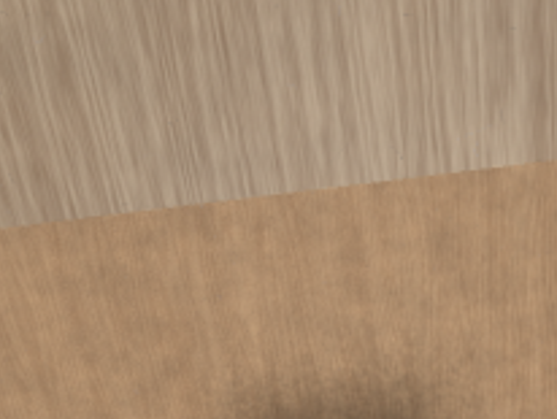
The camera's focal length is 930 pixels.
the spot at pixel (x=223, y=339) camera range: 1.688 m
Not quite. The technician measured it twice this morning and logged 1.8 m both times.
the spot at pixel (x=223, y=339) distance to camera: 1.8 m
